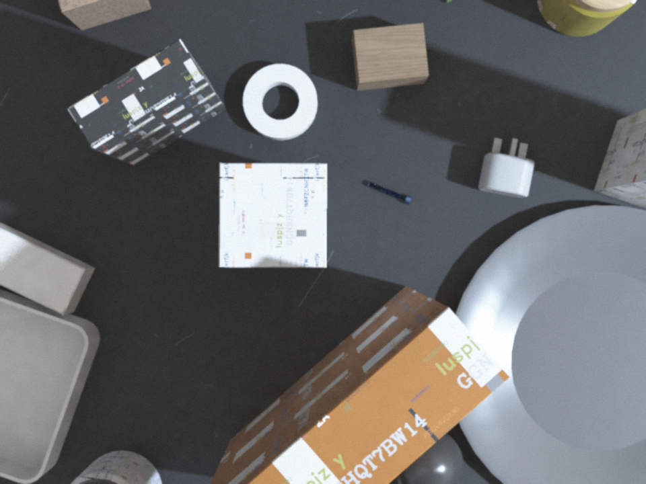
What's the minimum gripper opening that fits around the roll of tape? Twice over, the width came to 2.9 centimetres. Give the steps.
True span = 2.9 cm (from the question)
No estimate is needed, so the answer is 2.9 cm.
